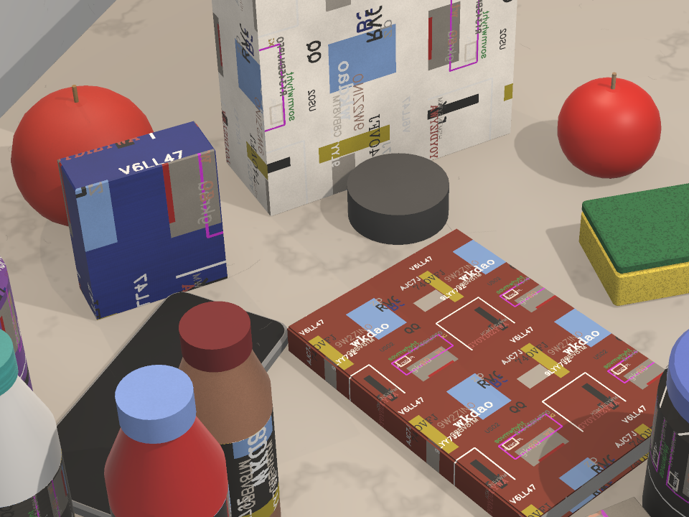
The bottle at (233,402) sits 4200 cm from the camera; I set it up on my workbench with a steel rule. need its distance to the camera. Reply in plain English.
About 67 cm, going by the photo. Is 4200 cm a typo?

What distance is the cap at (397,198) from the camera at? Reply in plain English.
89 cm, roughly.

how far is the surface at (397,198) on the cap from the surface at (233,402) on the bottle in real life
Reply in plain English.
I'd say 25.2 cm.

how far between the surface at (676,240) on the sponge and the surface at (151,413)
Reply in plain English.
roughly 35.3 cm

